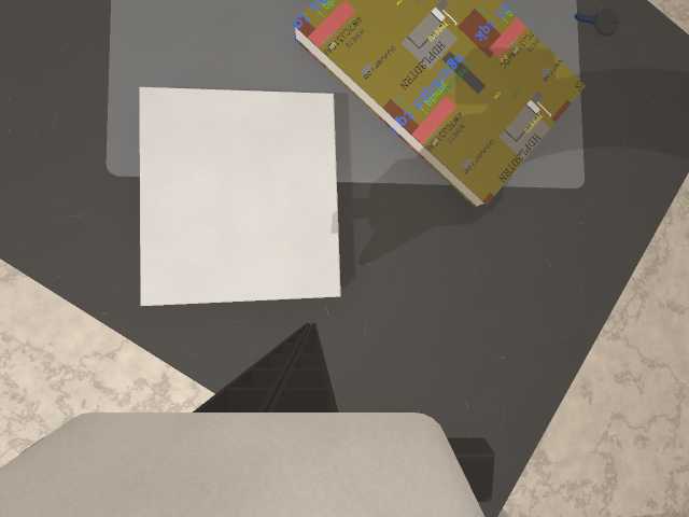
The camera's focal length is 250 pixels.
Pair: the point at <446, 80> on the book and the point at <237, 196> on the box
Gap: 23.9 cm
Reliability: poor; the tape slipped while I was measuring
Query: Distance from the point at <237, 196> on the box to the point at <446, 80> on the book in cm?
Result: Roughly 22.2 cm in a straight line.
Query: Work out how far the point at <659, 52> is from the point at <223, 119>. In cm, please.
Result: About 47.7 cm.
